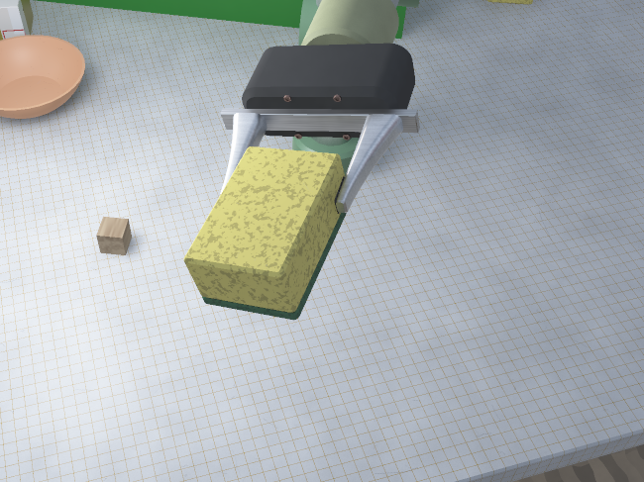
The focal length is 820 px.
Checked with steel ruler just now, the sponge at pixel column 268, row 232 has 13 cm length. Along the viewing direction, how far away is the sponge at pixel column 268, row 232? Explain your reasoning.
True span ≈ 13.0 cm (from the question)
Opposite edges: (232, 308), (303, 151)
Span in the image = √((303 - 232)² + (308 - 151)²) = 172 px
Distance = focal length · true span / span in the image = 820 · 13.0 / 172 = 62.0 cm
